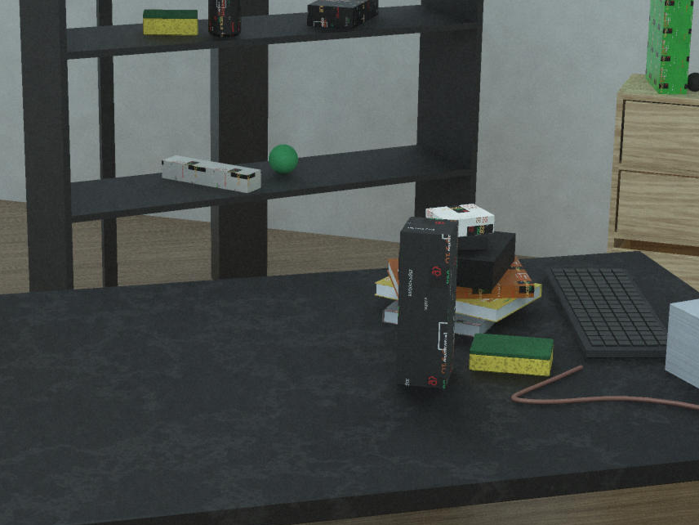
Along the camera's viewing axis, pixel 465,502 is 2.05 m out.
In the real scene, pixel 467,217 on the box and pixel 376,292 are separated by 0.22 m, point to point.
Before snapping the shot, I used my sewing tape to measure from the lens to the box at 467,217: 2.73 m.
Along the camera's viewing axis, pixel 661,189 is 3.96 m out.
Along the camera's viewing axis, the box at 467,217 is 2.73 m out.
